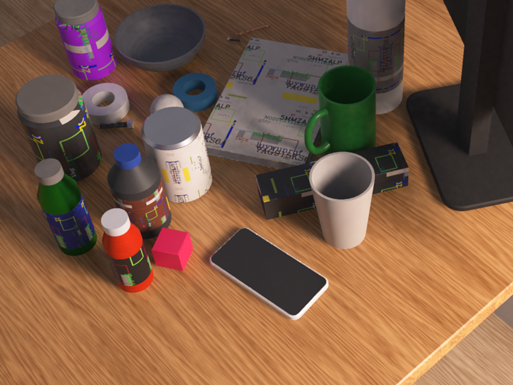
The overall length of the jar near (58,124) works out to 0.144 m.
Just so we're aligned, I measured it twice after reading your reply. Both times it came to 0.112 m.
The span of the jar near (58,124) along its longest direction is 0.112 m.
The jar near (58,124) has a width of 0.063 m.
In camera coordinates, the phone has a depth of 0.862 m.
